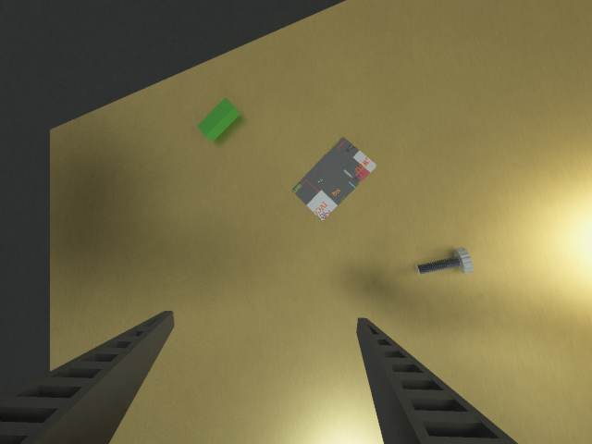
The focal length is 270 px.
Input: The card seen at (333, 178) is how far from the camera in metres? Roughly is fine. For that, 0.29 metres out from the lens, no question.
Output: 0.29 metres.
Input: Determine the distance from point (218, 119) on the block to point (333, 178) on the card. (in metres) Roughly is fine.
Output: ~0.16 metres.
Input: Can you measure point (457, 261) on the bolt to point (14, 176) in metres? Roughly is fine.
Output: ~2.42 metres.
